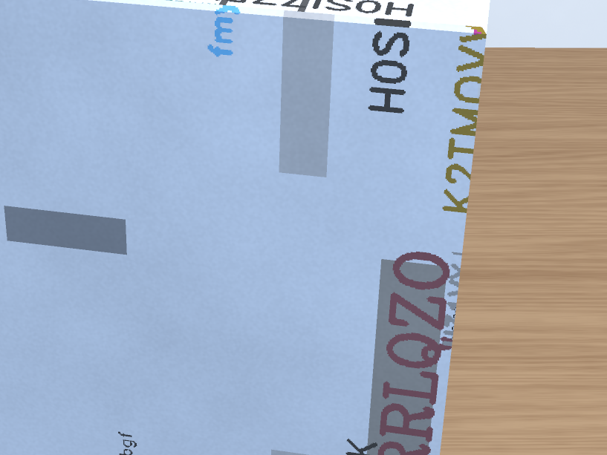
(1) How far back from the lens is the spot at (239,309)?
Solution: roughly 233mm
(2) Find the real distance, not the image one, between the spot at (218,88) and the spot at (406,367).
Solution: roughly 62mm
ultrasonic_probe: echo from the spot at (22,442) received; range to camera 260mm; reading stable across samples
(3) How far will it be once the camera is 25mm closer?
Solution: 235mm
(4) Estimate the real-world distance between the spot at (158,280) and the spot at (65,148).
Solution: roughly 30mm
